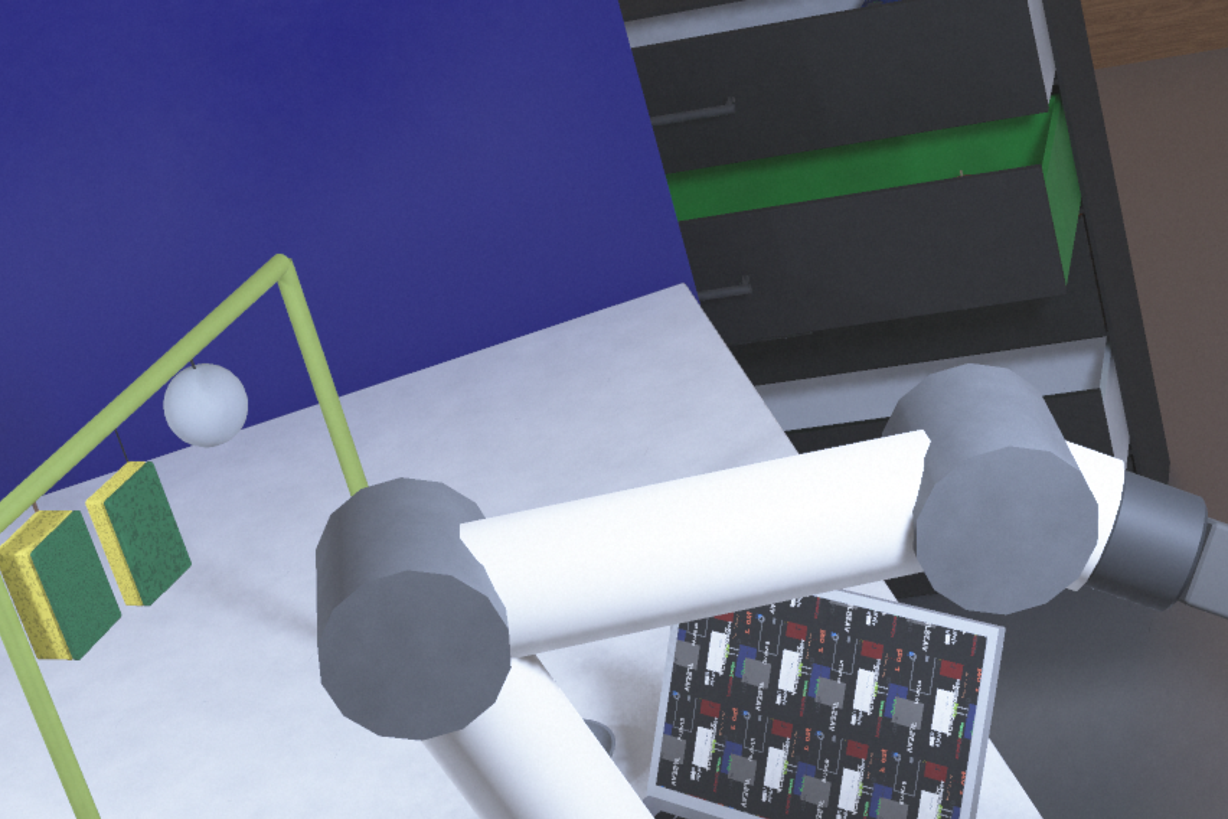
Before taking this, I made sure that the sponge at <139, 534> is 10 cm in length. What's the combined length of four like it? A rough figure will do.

That comes to 40 cm.

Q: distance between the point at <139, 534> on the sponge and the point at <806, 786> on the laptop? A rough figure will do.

Straight line: 54 cm.

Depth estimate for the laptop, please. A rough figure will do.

It's 233 cm away.

